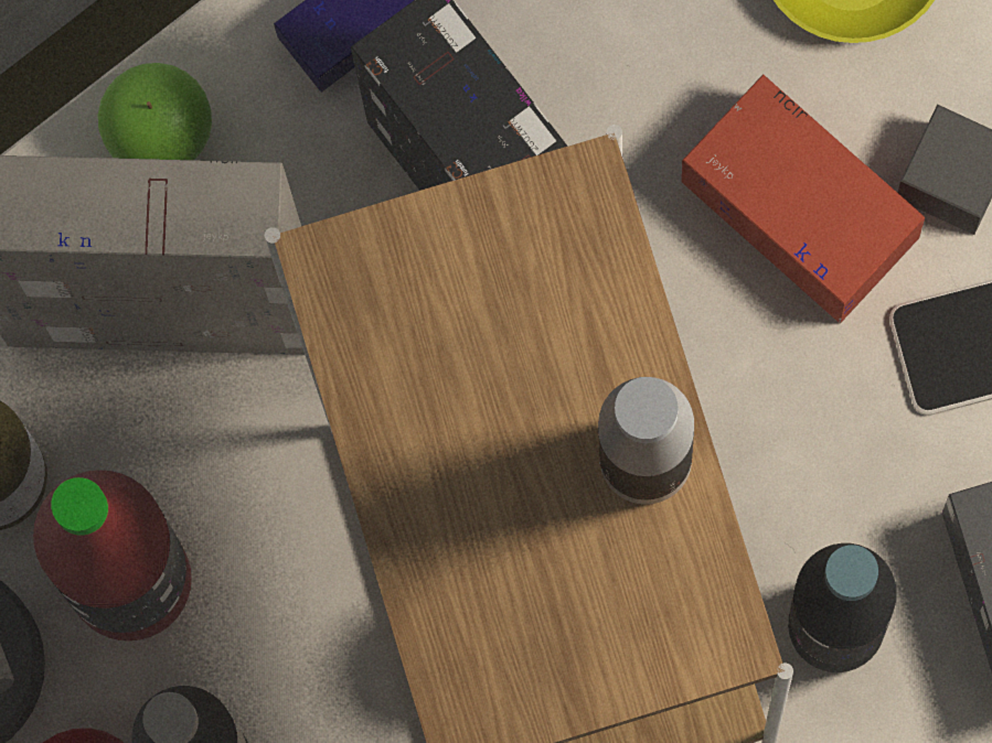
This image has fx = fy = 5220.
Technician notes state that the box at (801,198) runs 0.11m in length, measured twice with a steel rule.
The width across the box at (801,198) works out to 0.07m.
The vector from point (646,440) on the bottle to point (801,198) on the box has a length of 0.58m.
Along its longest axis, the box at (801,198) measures 0.11m.
